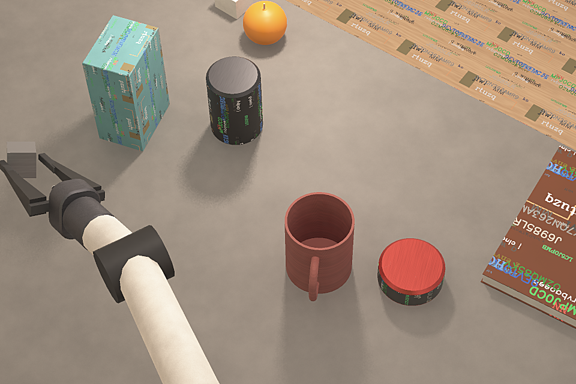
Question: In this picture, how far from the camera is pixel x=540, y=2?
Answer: ~2.9 m

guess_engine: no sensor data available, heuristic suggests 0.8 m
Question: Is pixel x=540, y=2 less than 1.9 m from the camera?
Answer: no

